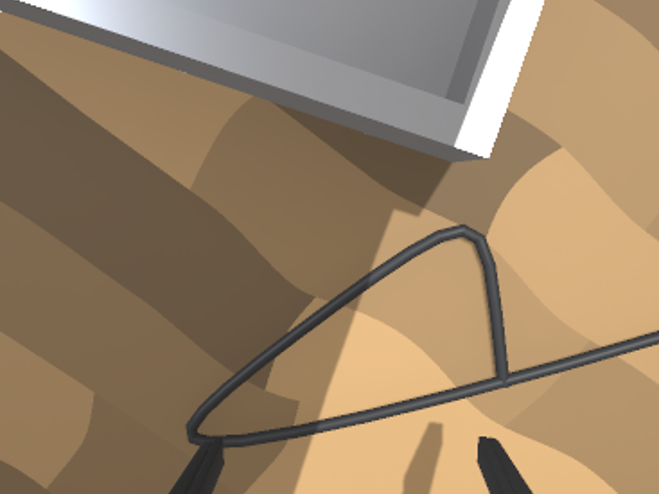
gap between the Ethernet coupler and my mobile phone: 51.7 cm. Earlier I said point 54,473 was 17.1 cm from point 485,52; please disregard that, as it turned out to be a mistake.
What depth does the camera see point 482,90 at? About 10.1 cm
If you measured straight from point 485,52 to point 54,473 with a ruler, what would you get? About 16.6 cm
